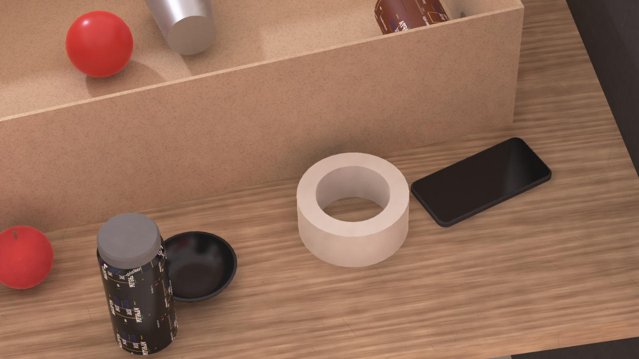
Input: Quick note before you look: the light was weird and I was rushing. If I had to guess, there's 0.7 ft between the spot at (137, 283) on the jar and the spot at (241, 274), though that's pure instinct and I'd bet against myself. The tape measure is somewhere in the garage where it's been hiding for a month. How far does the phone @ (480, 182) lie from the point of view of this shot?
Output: 5 ft
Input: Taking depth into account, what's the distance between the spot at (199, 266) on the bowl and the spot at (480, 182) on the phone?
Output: 1 ft
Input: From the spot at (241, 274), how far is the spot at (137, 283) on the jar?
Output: 0.6 ft
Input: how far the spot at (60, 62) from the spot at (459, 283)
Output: 1.8 ft
